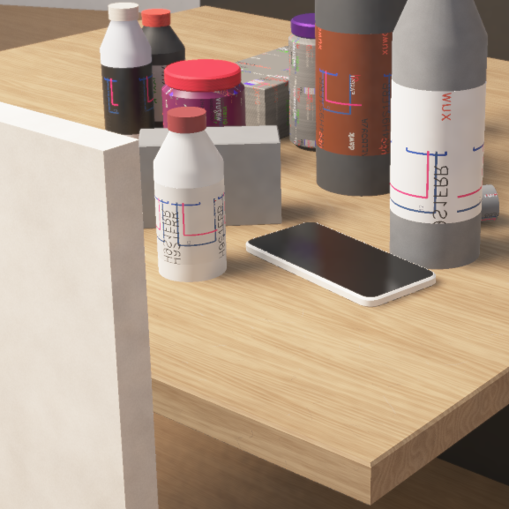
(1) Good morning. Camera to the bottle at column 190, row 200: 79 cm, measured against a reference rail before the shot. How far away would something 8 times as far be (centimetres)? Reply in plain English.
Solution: That comes to 632 cm.
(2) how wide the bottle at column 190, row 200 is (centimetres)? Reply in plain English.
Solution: Width-wise, the bottle at column 190, row 200 comes in at 4.1 cm.
